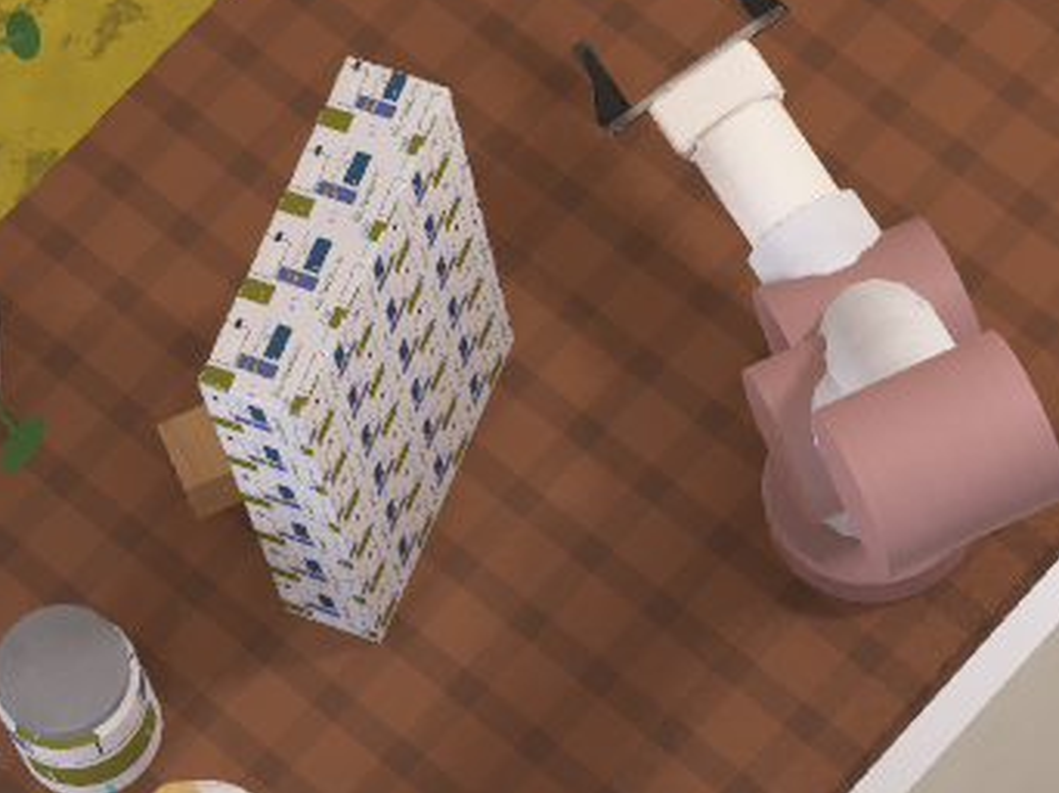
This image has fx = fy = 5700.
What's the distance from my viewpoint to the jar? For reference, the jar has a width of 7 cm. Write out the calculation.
Real span ≈ 7.0 cm, as given
Opposite edges: (9, 733), (139, 668)
Span in the image = √((139 − 9)² + (733 − 668)²) = 145 px
Distance from the camera = focal length × real span / span in the image = 5700 × 7.0 / 145 = 275.2 cm
